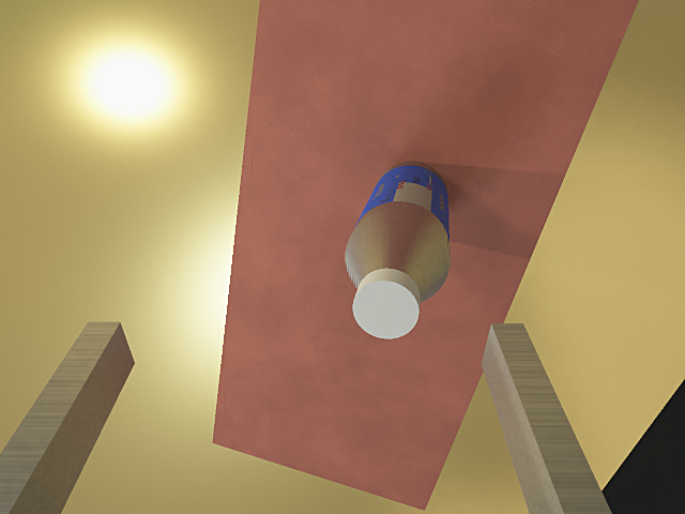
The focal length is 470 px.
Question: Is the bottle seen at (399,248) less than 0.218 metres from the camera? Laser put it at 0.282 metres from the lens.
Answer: No

